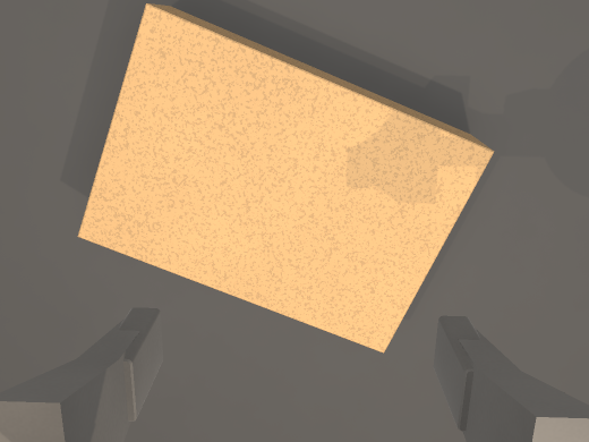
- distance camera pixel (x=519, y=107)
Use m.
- ~0.361 meters
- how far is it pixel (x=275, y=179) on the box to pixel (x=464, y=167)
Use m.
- ~0.114 meters
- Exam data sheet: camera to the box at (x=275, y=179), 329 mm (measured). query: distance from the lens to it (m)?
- 0.329 meters
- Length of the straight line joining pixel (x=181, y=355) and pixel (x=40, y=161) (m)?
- ~0.185 meters
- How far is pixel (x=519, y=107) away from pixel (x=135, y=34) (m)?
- ~0.261 meters
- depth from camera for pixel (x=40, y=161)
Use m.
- ~0.387 meters
